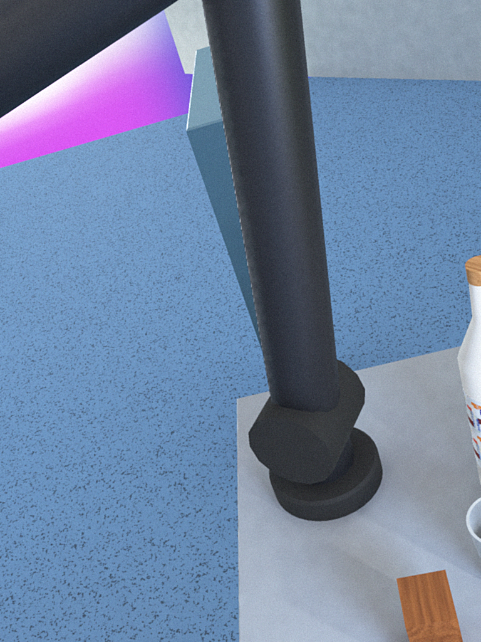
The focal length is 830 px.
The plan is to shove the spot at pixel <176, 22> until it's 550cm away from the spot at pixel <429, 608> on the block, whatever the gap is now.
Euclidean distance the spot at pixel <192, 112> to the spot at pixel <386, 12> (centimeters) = 305.2
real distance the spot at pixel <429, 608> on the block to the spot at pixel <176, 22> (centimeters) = 543.1
